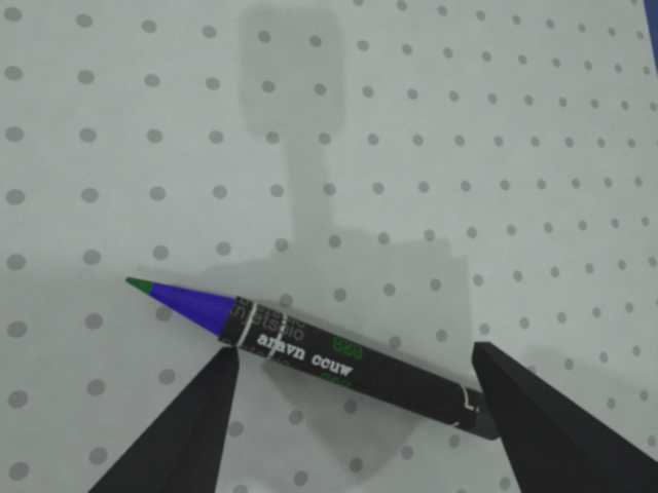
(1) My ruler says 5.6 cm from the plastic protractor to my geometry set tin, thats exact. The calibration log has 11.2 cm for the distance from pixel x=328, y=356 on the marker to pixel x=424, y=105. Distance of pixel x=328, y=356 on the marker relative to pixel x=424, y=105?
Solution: 11.2 cm
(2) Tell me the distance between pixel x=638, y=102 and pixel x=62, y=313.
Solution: 27.6 cm
